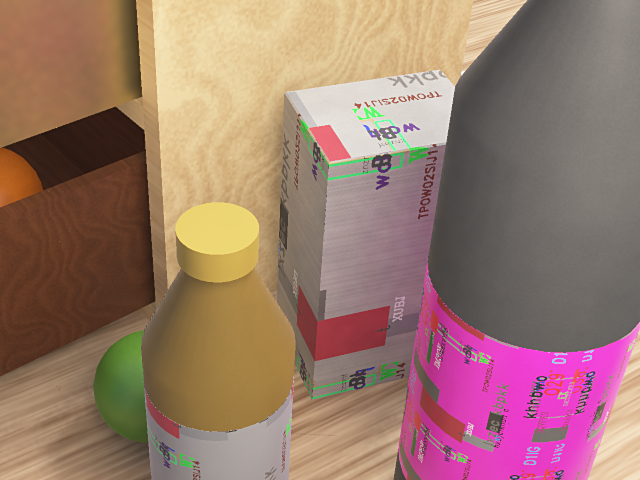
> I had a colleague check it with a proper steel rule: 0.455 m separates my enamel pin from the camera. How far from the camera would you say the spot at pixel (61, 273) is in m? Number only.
0.537
